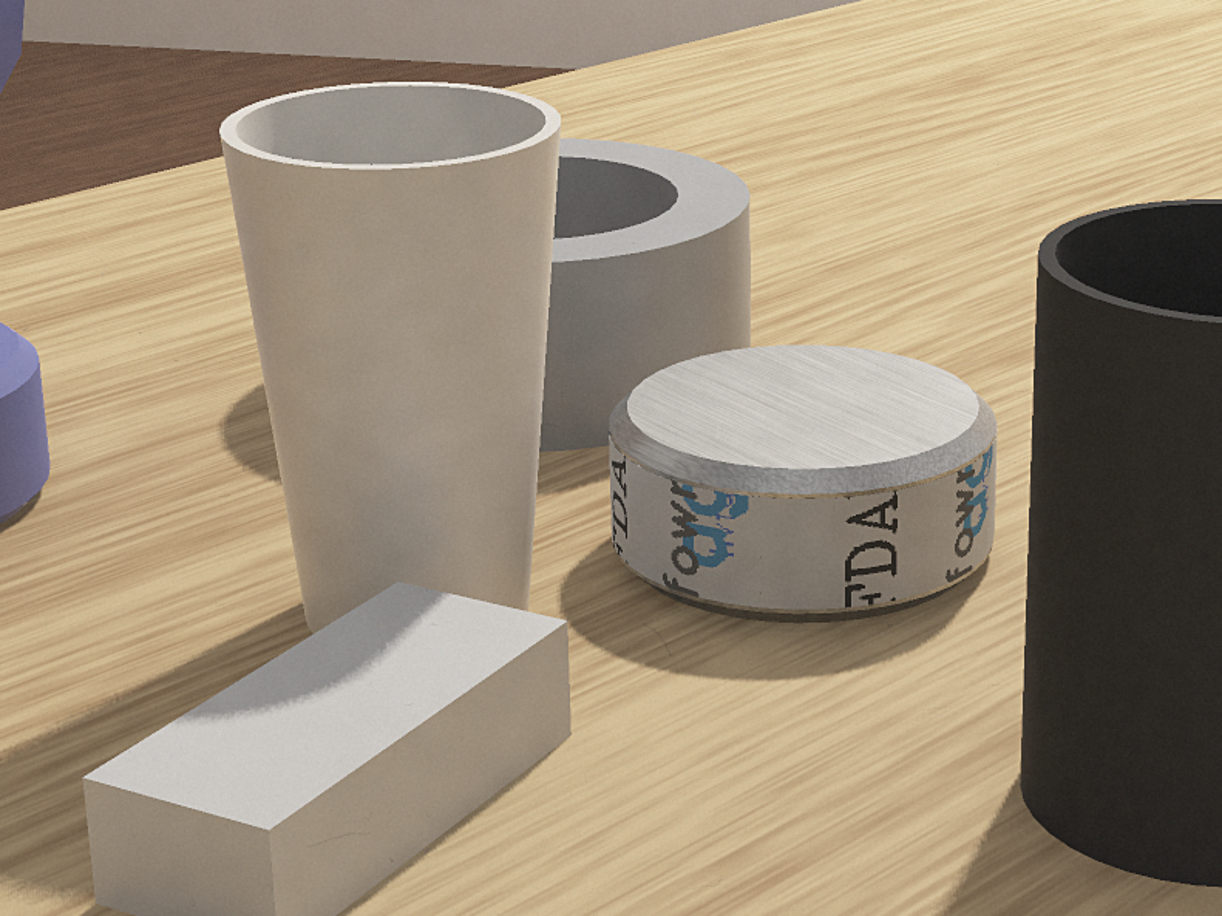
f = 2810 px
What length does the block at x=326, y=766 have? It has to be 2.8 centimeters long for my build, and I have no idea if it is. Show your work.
Depth ≈ 50.4 cm
Edge pixels: (114, 909), (567, 627)
Span in the image = √((567 − 114)² + (909 − 627)²) = 534 px
True span = depth × span in the image ÷ focal length = 50.4 × 534 ÷ 2810 = 9.6 cm
